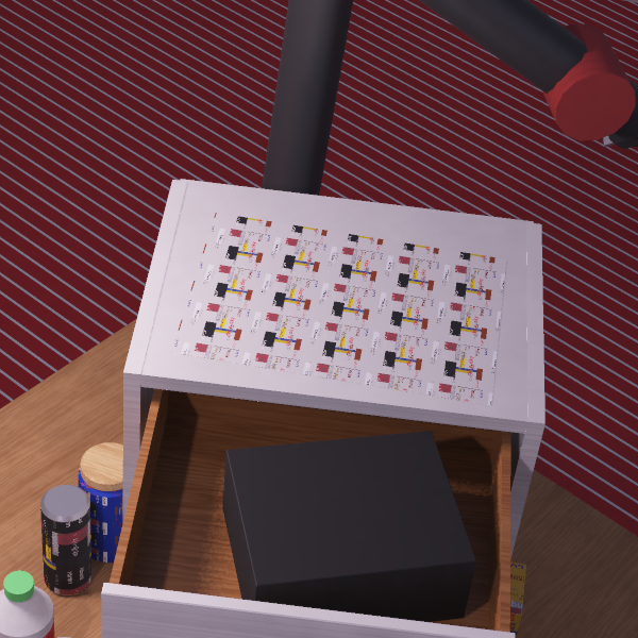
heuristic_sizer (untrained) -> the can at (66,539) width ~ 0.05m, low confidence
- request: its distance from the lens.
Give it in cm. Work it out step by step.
True size ≈ 5.1 cm
Edges: (42, 540), (90, 539)
Apparent size = √((90 - 42)² + (540 - 539)²) = 48 px
Focal length ≈ 1650 px
Depth = focal length × true size / apparent size = 1650 × 5.1 / 48 = 175.3 cm
